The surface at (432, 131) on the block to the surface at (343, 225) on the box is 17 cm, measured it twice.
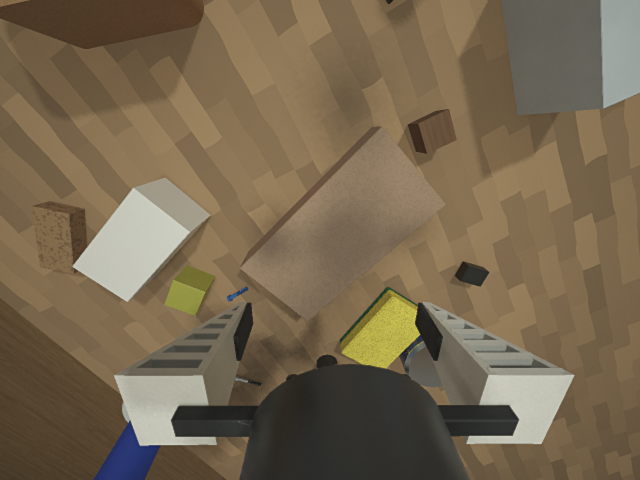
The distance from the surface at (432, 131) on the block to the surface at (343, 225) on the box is 17 cm.
